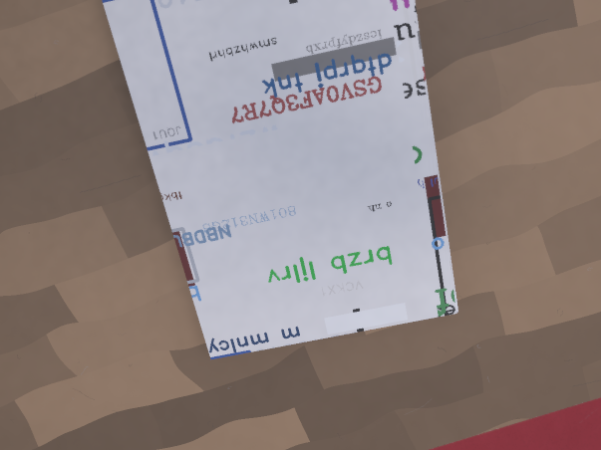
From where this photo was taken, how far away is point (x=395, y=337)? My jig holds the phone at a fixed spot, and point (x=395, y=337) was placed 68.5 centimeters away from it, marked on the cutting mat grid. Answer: 68.5 centimeters
